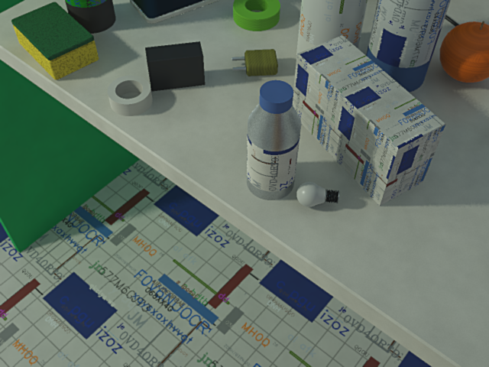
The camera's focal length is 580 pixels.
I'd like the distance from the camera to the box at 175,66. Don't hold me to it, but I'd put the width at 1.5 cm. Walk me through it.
Actual span ≈ 6.5 cm
Opposite edges: (148, 69), (203, 62)
Span in pixels = sqrt((203 - 148)^2 + (69 - 62)^2) = 55 px
Depth = focal length * actual span / span in pixels = 580 * 6.5 / 55 = 68.5 cm
